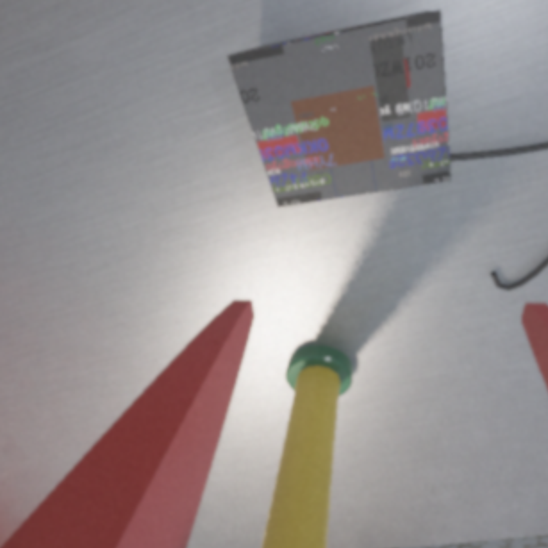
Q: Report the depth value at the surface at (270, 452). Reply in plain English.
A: Close to 0.667 m.
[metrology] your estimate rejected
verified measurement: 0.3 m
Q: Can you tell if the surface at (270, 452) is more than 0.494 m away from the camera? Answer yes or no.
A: No.
